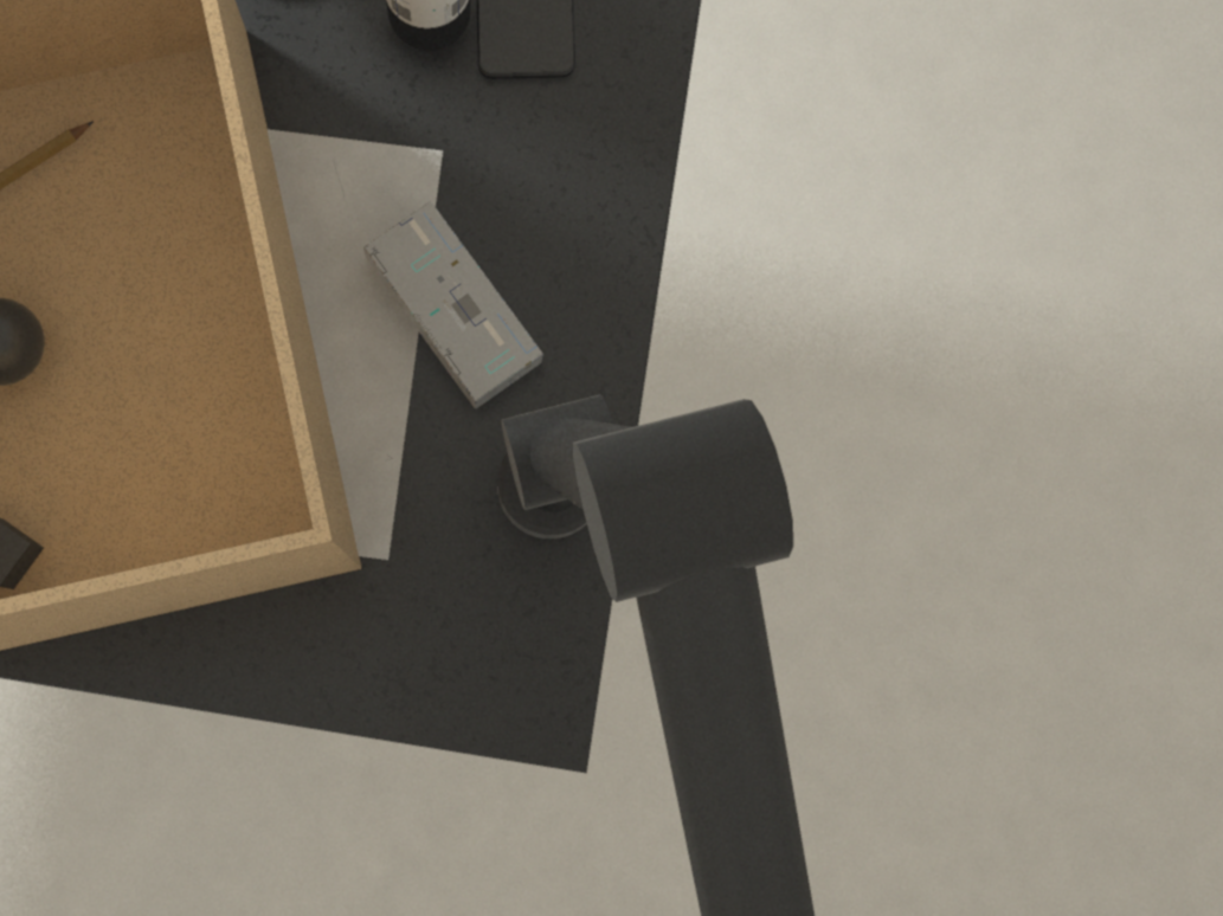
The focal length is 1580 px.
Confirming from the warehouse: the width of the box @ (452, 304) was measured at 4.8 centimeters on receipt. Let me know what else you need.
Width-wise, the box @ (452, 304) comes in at 4.8 centimeters.
